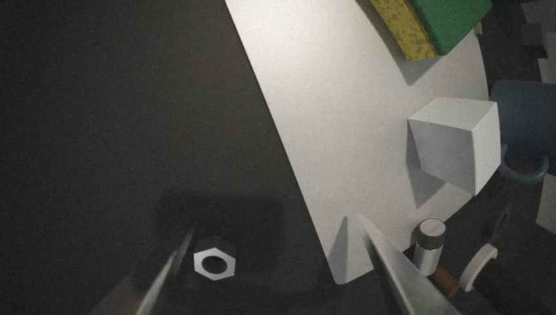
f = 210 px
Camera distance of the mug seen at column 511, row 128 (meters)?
0.11 meters
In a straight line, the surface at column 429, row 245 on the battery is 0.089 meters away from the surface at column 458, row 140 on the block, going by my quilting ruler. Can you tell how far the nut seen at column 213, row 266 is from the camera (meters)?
0.116 meters
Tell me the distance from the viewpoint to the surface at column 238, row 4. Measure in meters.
0.085 meters
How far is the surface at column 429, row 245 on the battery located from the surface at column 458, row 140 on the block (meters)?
0.089 meters
